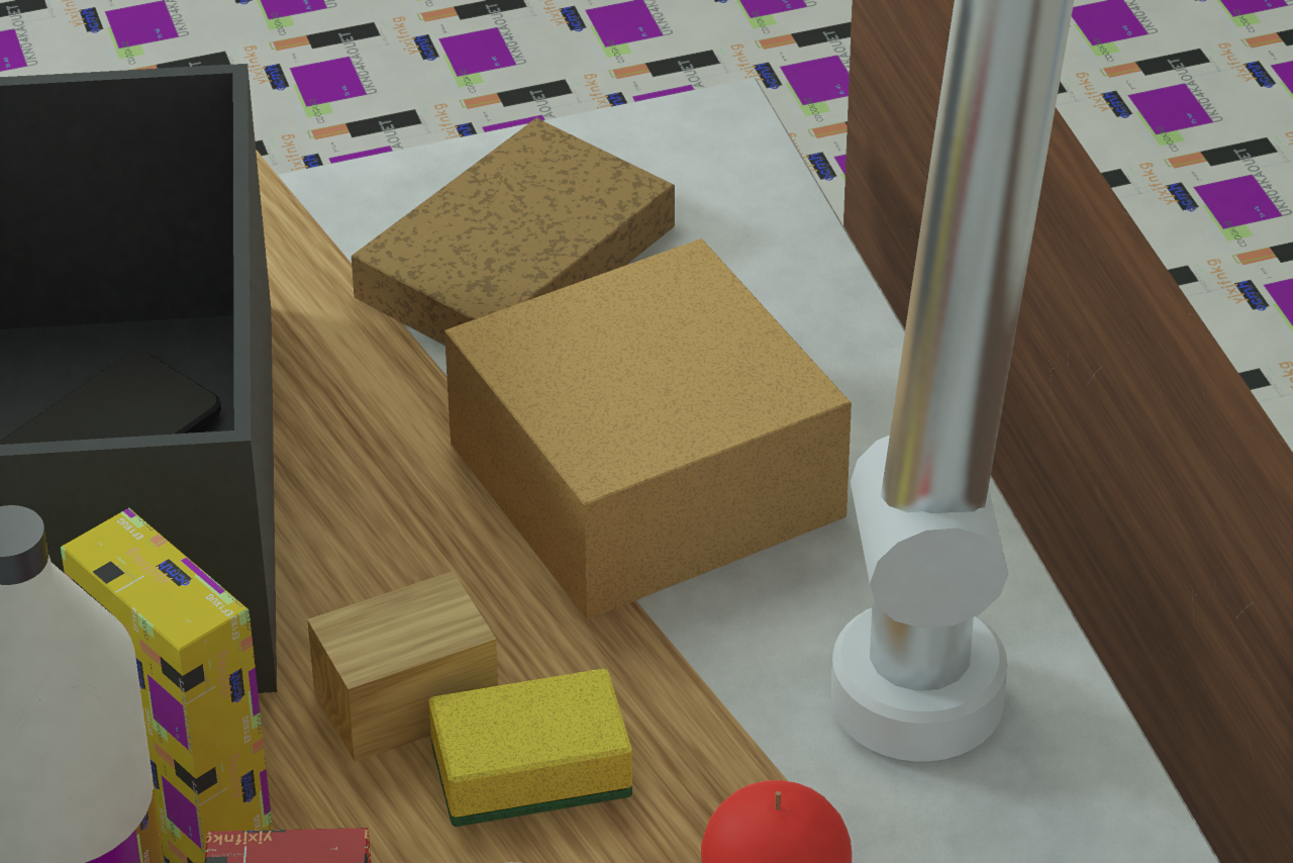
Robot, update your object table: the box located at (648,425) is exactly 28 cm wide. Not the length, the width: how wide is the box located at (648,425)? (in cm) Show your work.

True size ≈ 28.0 cm (as stated)
There's nothing to calculate: the width is 28.0 cm.
